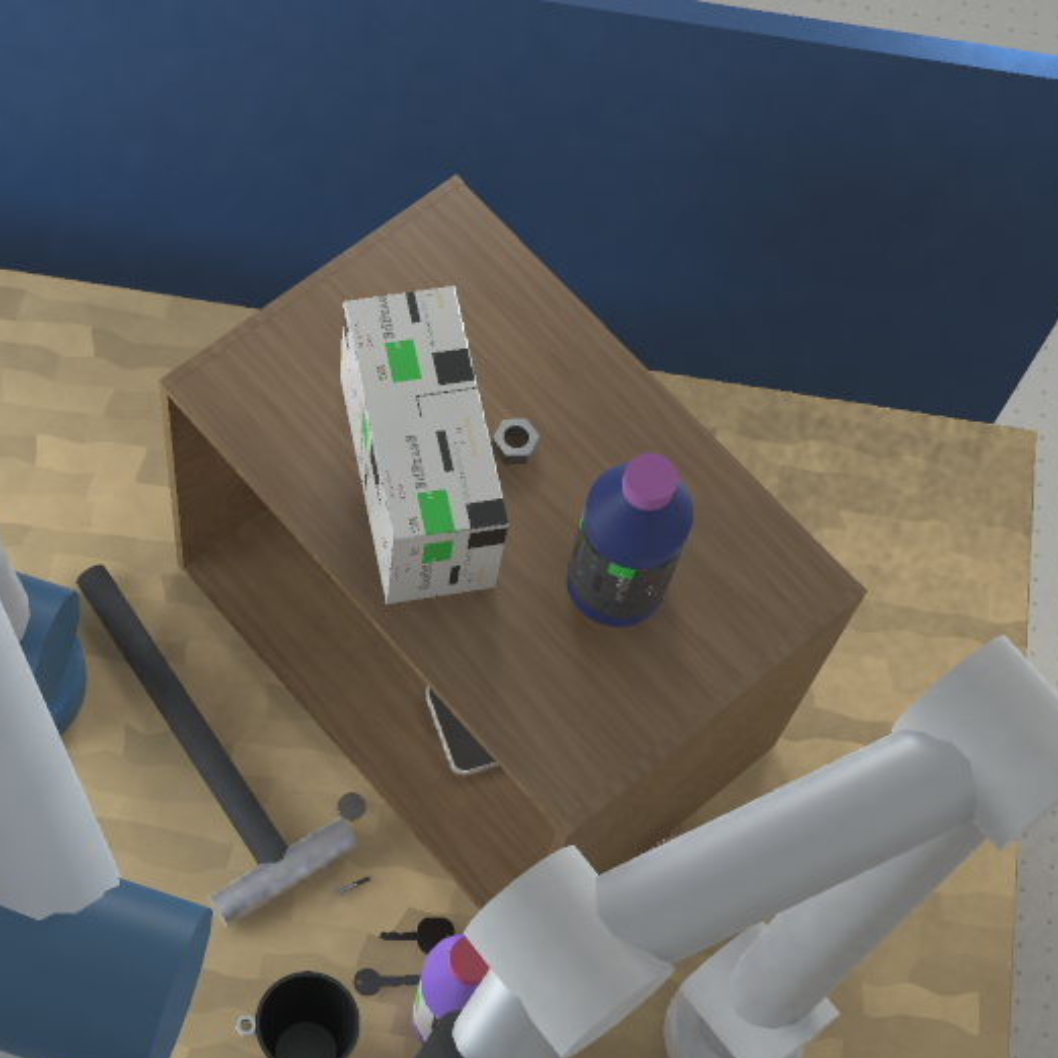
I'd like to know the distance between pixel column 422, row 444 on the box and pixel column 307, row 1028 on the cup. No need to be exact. 0.5m
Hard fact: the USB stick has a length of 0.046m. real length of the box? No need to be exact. 0.2m
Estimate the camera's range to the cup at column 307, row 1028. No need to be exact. 1.6m
